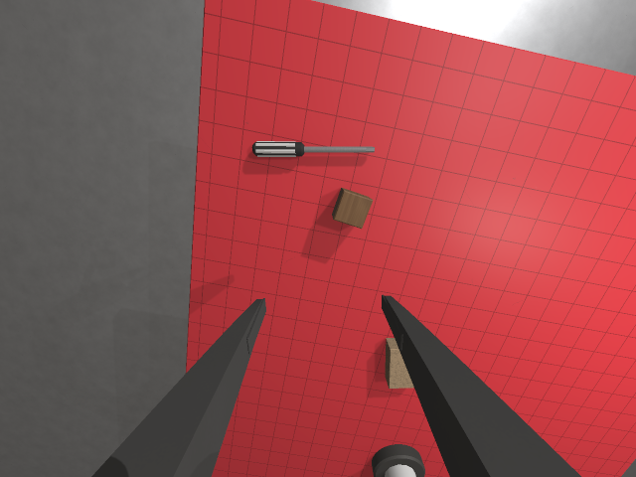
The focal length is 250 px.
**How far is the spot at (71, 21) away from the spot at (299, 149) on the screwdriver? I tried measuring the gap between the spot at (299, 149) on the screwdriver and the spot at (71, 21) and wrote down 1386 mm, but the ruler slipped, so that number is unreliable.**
1068 mm

